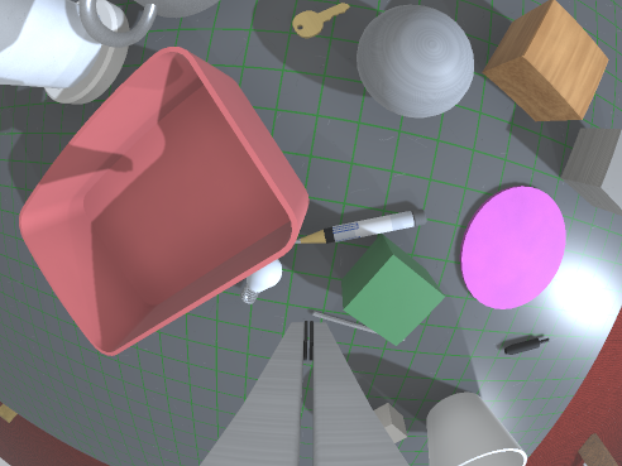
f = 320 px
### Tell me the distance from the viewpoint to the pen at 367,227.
It's 20.8 cm away.

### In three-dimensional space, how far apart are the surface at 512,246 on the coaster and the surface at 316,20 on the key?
About 21.4 cm apart.

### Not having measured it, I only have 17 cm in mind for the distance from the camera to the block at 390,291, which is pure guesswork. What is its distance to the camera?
About 18.2 cm from the camera.

